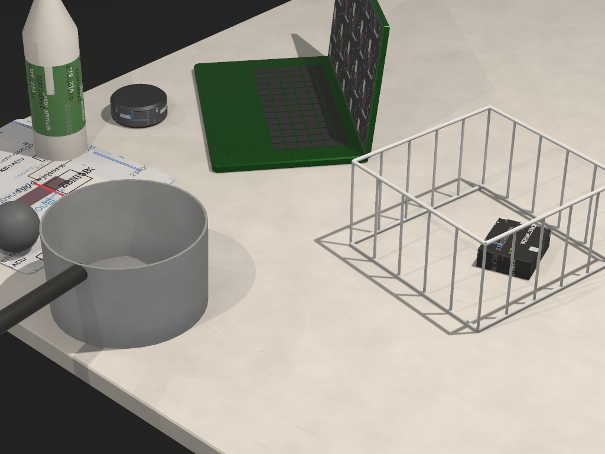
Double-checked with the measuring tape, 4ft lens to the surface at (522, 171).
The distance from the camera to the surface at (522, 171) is 4ft.
